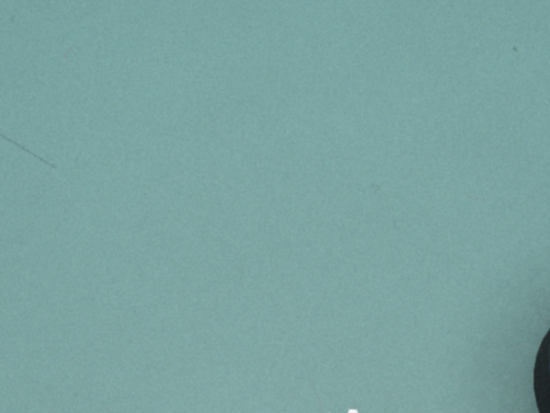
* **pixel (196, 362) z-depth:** 32 cm
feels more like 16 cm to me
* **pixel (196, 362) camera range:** 32 cm
